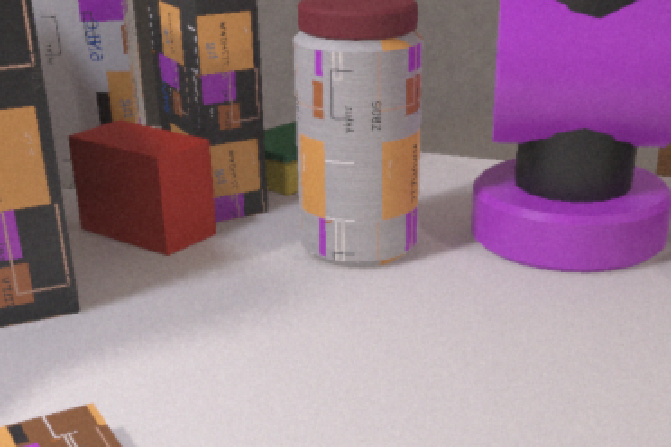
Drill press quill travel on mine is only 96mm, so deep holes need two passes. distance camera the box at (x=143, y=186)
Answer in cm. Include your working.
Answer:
True size ≈ 8.8 cm
Edge pixels: (77, 193), (212, 182)
Size in pixels = sqrt((212 - 77)^2 + (193 - 182)^2) = 135 px
Focal length ≈ 1020 px
Distance = focal length * true size / size in pixels = 1020 * 8.8 / 135 = 66.5 cm
